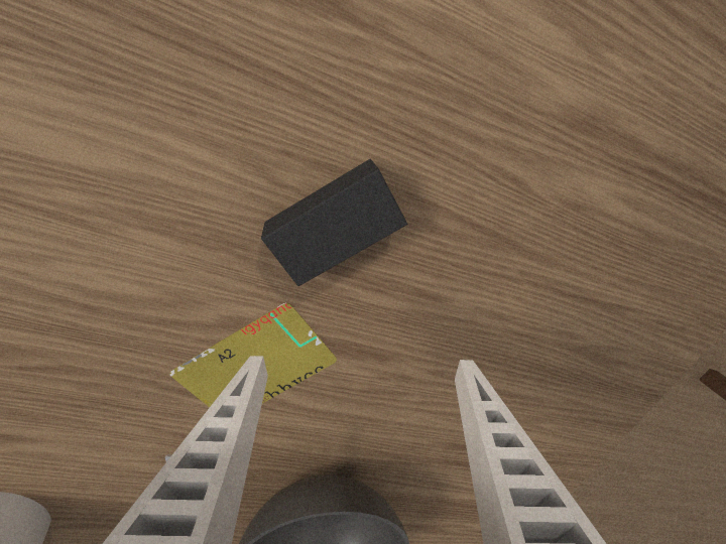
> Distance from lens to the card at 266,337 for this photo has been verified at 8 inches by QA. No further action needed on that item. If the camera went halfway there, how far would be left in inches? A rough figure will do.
4
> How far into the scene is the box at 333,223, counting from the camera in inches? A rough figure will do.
6
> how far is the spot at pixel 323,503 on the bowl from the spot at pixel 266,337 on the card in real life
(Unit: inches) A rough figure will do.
4
